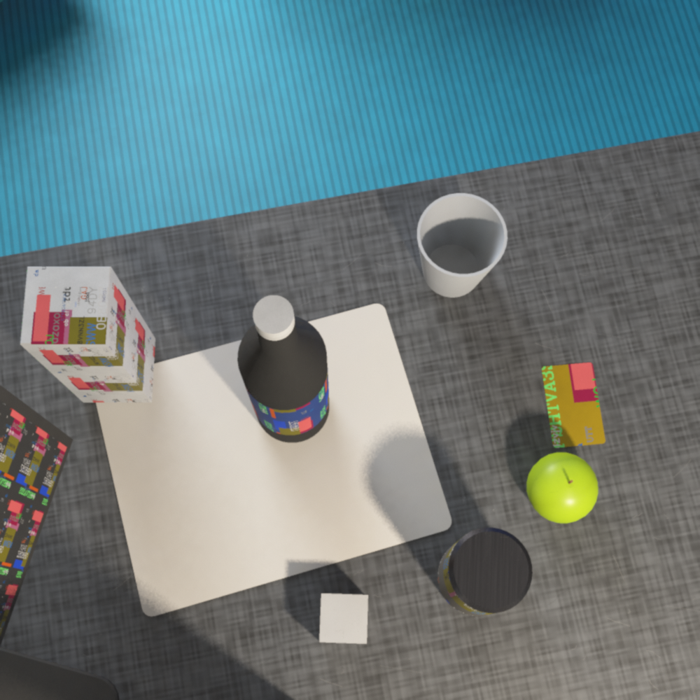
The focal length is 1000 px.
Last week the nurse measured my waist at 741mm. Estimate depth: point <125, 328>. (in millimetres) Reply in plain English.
Point <125, 328> is at a depth of 897mm.
